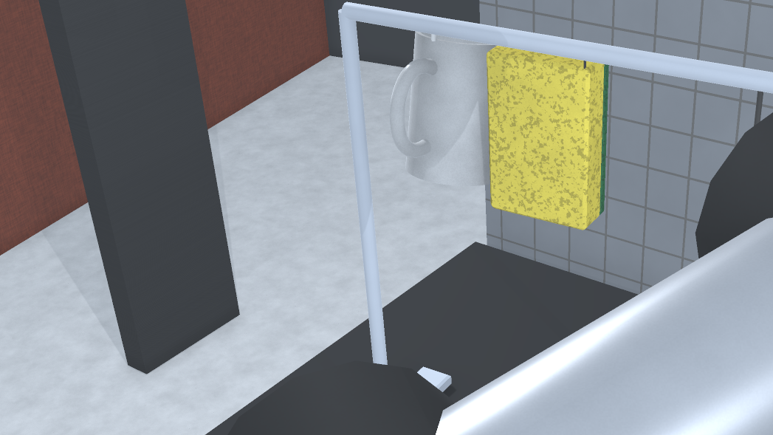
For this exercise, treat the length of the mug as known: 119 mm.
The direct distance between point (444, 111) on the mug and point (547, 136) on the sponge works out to 91 mm.
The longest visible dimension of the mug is 119 mm.
